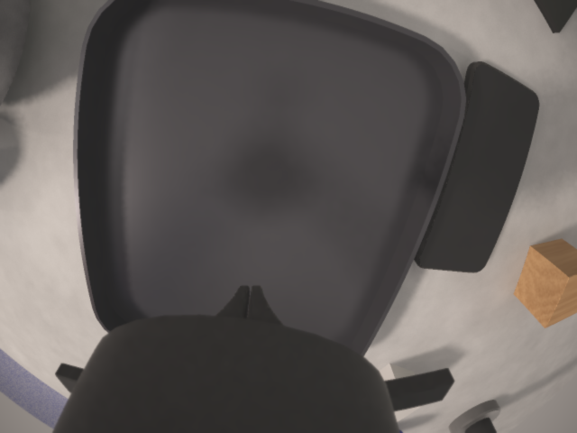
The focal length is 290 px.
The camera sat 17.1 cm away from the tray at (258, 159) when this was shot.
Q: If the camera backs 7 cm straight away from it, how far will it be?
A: 24.1 cm
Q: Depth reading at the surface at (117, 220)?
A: 18.4 cm
